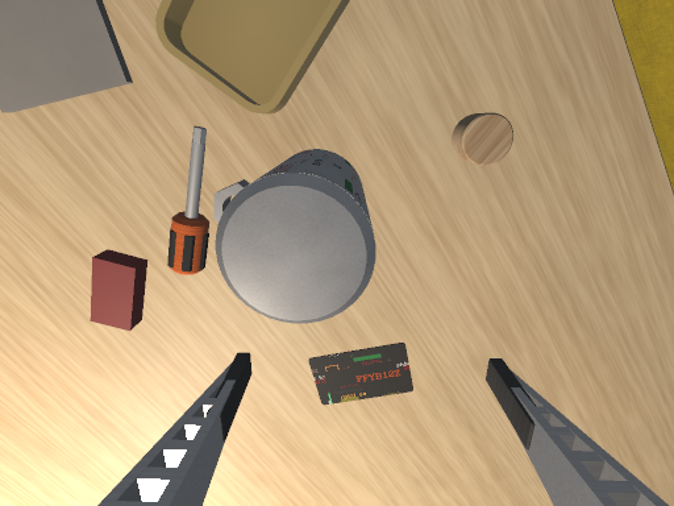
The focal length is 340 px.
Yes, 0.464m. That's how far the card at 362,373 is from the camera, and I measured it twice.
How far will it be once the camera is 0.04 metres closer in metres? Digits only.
0.424
